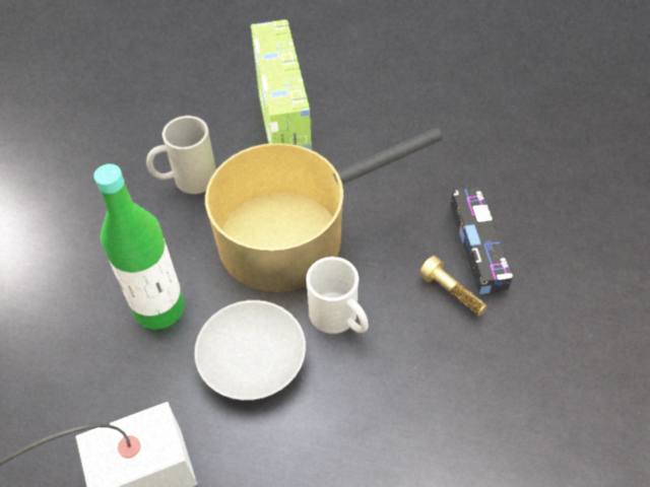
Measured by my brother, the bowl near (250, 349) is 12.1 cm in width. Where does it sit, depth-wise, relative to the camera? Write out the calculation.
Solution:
Physical span = 12.1 cm, as given
Edges: (195, 350), (305, 350)
Span in the image = 305 - 195 = 110 px
Focal length ~ 740 px
Distance from the camera = focal length * physical span / span in the image = 740 * 12.1 / 110 = 81.4 cm
